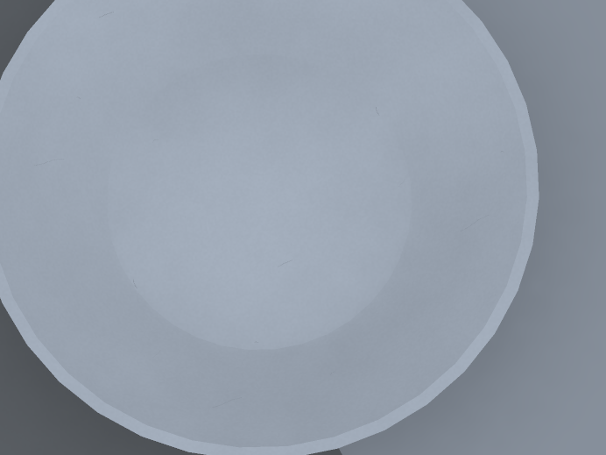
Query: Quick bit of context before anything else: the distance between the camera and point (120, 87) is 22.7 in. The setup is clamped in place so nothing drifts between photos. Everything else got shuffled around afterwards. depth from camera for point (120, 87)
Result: That's 22.7 in.
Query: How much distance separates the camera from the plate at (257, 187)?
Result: 22.6 in from the camera.
